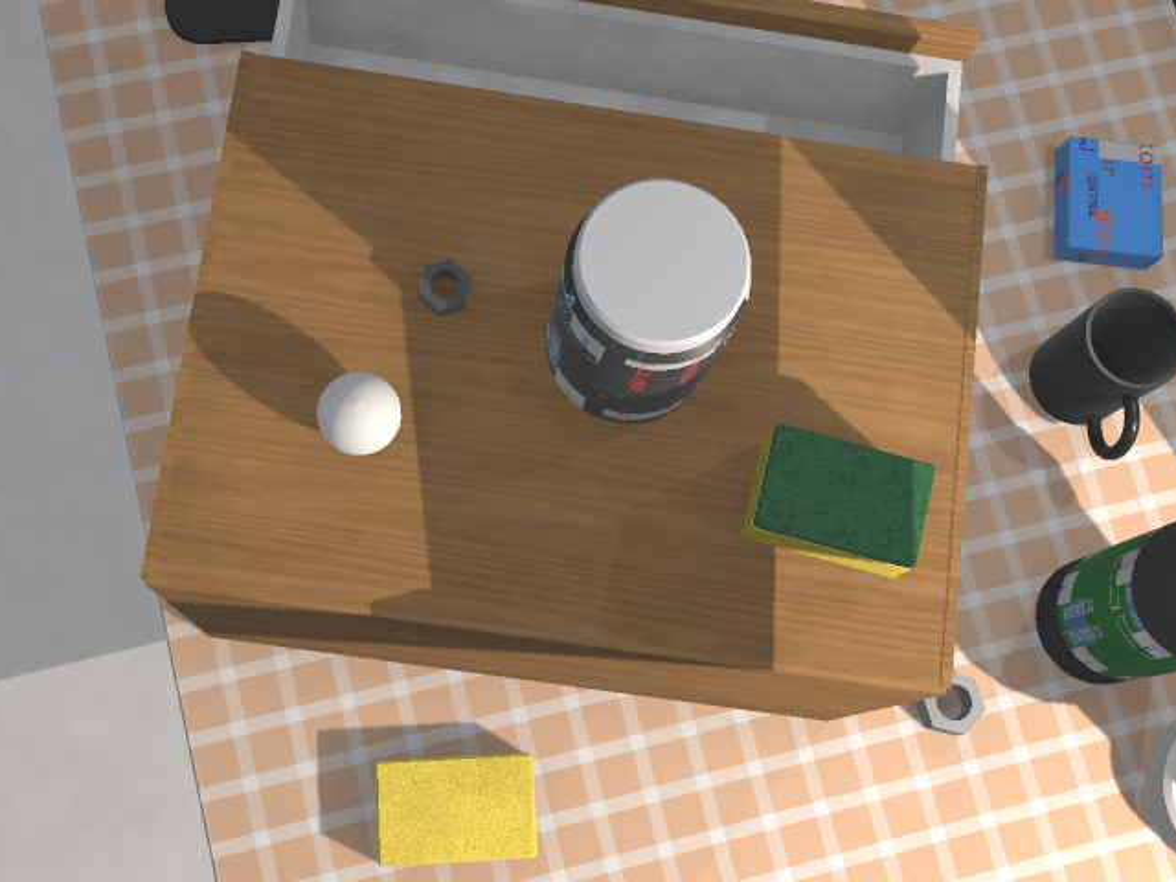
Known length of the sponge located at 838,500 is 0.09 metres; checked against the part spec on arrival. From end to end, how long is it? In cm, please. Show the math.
Physical size ≈ 9.0 cm (your figure)
Answer: 9.0 cm
